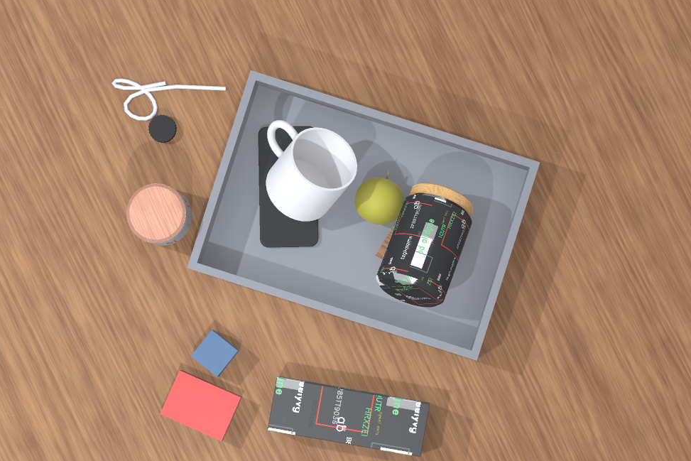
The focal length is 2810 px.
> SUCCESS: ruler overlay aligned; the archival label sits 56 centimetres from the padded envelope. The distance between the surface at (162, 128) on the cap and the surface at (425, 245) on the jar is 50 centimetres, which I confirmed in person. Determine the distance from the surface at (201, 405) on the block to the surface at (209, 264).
about 24 centimetres
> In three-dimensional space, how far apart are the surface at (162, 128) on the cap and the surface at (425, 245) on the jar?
50 centimetres
